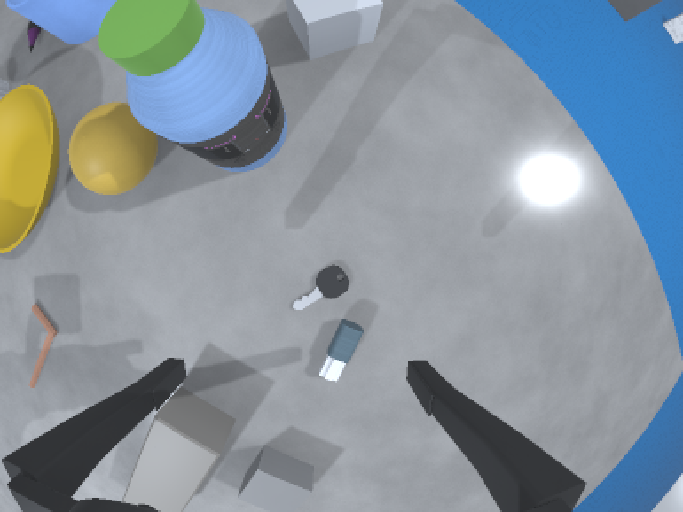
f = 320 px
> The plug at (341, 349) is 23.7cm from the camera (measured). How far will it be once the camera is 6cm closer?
17.7cm
